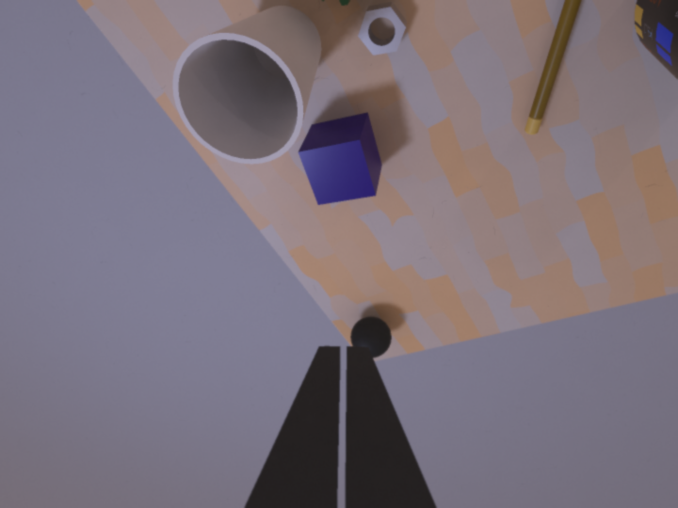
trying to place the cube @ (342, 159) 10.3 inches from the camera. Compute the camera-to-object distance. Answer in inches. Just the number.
12.6
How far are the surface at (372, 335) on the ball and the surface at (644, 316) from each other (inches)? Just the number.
44.7
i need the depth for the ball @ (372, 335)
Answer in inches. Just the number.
17.6
